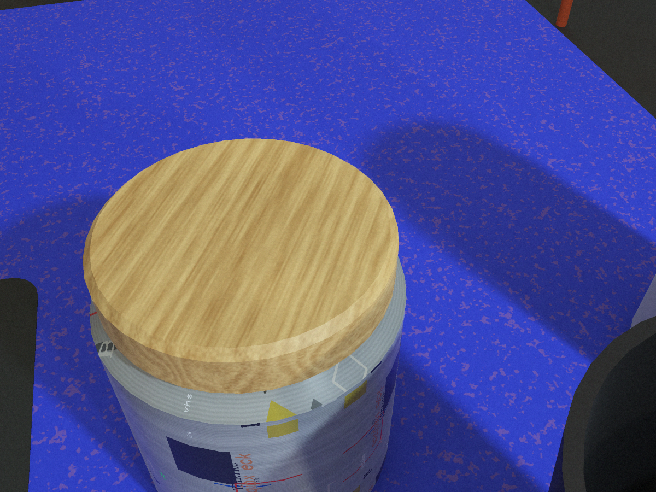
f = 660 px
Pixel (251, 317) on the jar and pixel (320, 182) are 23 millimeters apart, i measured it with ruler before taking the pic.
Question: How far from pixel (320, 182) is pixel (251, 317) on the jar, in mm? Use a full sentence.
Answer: Pixel (251, 317) on the jar and pixel (320, 182) are 23 millimeters apart.

